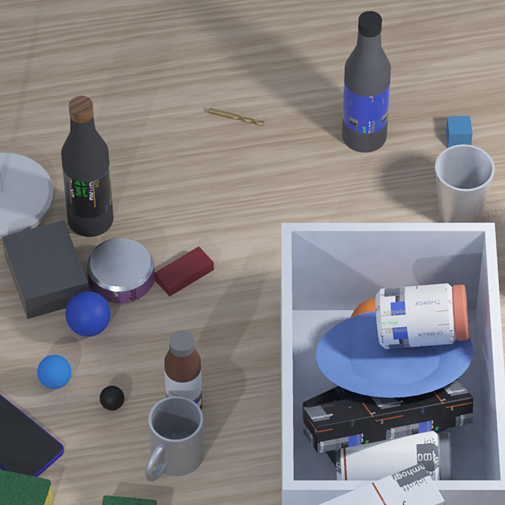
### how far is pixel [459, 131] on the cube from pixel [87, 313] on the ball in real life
0.57 m

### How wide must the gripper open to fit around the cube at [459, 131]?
0.03 m

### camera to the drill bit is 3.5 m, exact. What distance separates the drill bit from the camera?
3.5 m

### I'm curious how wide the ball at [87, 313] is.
0.05 m

